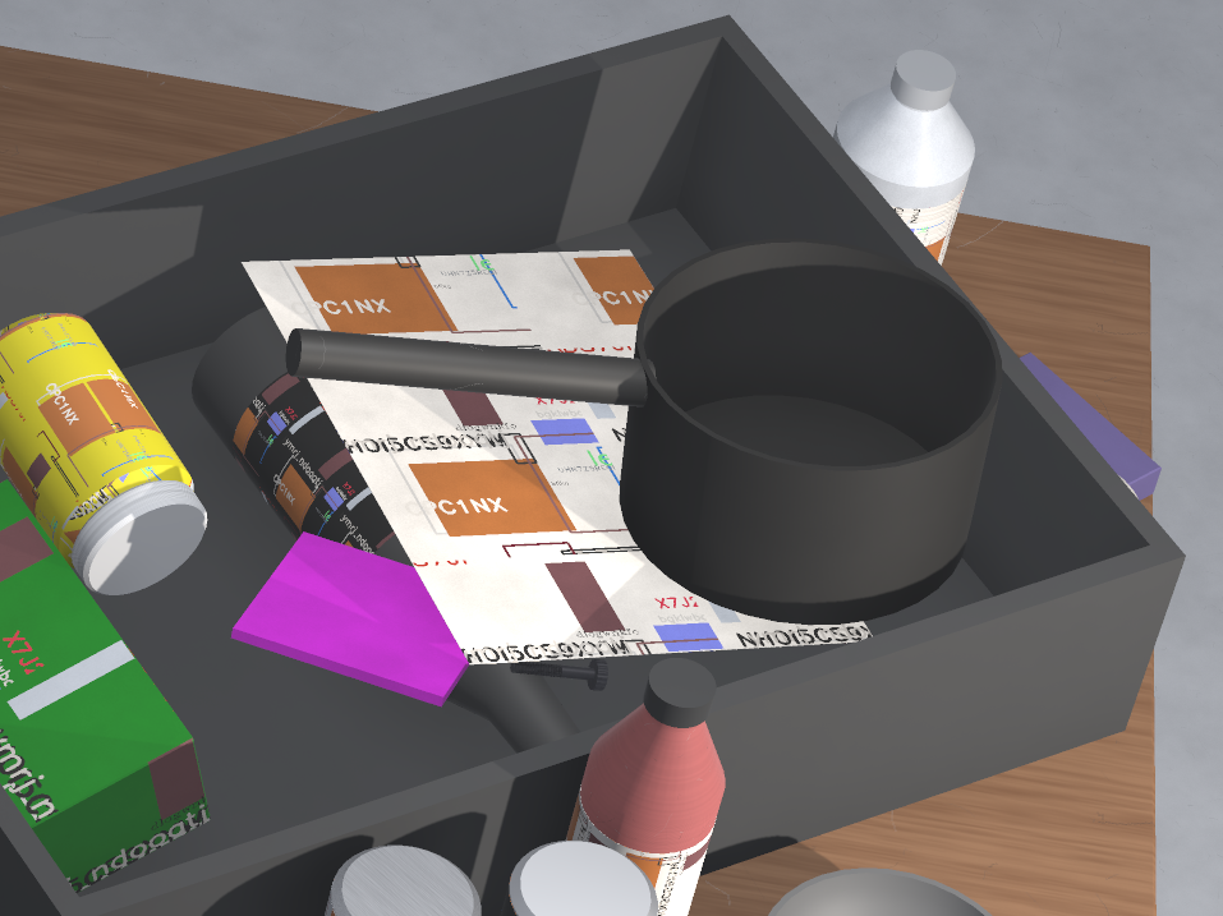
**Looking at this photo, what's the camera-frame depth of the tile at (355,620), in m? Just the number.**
3.34

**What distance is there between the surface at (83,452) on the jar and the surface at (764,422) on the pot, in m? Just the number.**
0.36

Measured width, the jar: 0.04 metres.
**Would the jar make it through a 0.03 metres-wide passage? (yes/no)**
no

